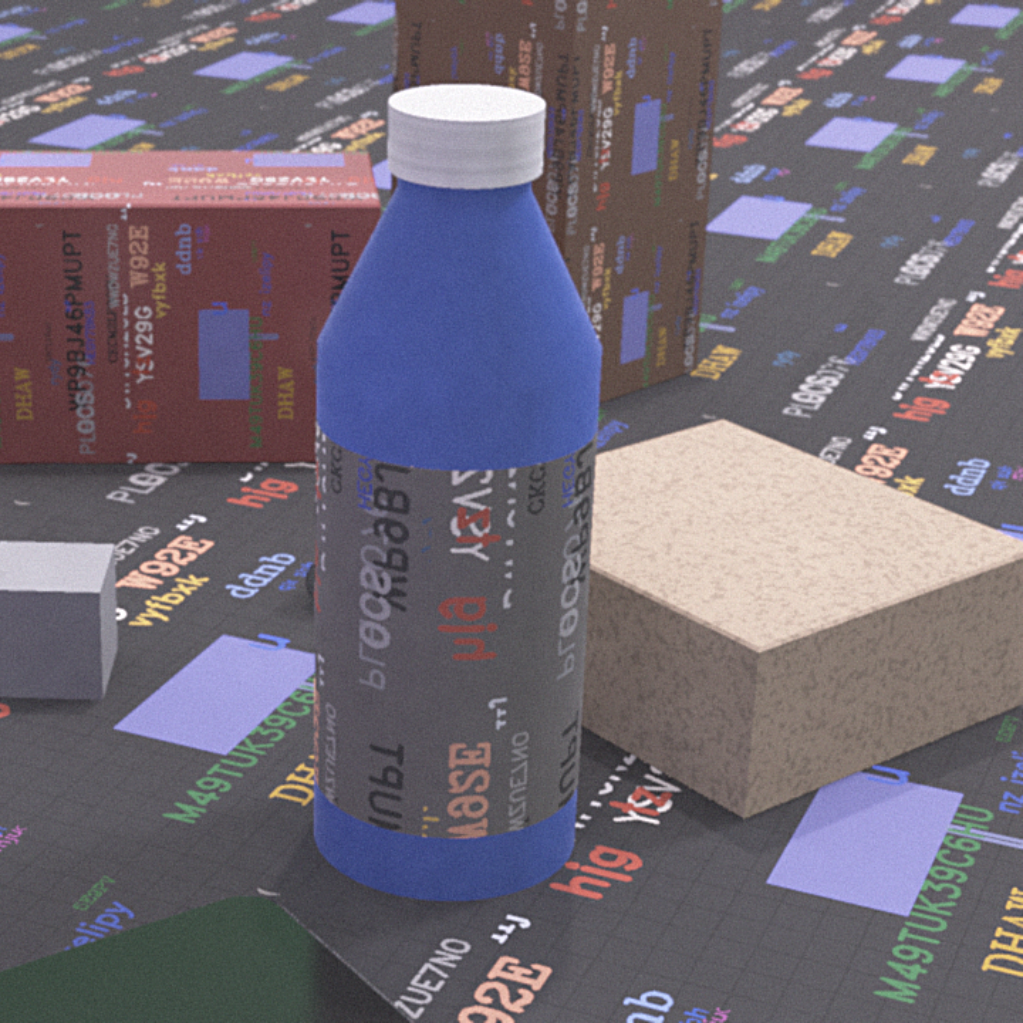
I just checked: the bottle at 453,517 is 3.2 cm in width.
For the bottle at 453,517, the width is 3.2 cm.
